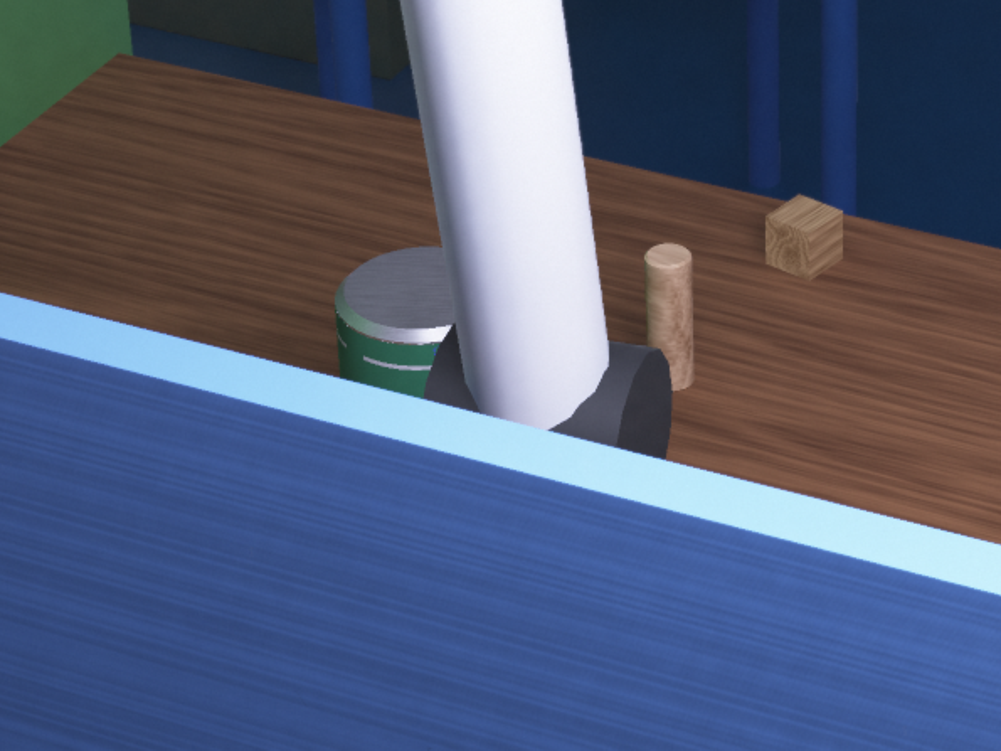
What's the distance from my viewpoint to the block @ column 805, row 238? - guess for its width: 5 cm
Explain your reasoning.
Actual span ≈ 3.6 cm
Opposite edges: (766, 238), (842, 238)
Apparent span = 842 - 766 = 76 px
Focal length ≈ 3960 px
Depth = focal length × actual span / apparent span = 3960 × 3.6 / 76 = 187.6 cm
